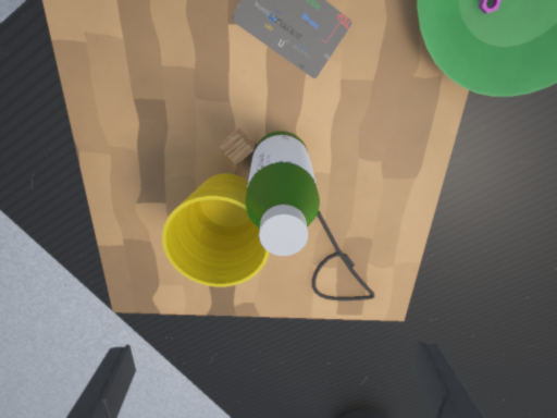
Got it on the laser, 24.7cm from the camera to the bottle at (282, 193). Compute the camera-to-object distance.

24.7cm

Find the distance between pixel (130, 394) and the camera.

around 189.2cm

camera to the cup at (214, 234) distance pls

around 38.7cm

